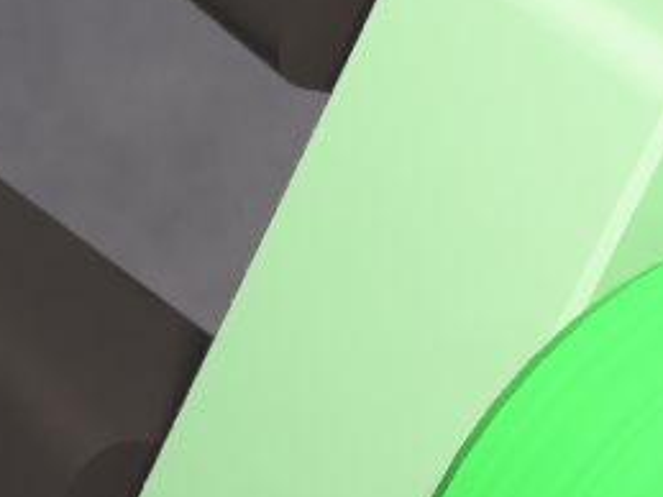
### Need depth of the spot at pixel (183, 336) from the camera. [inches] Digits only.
13.7

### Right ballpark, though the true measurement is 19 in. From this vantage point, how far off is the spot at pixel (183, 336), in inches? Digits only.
19

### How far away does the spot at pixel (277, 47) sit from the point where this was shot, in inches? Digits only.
16.6

